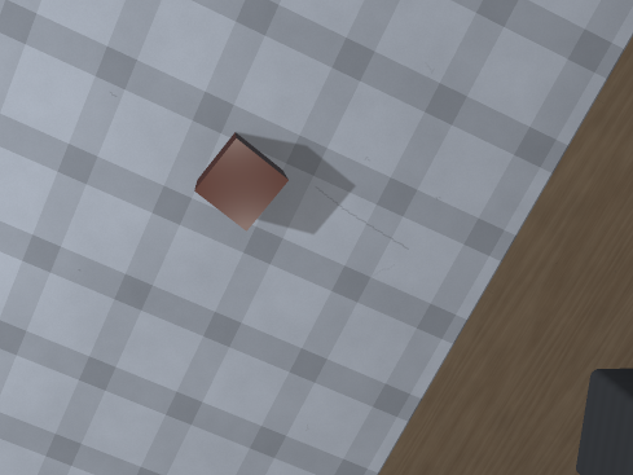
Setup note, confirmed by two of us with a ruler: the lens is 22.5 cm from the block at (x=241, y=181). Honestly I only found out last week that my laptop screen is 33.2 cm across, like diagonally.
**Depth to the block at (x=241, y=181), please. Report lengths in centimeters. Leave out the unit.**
22.5

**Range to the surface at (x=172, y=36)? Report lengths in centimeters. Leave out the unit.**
23.1

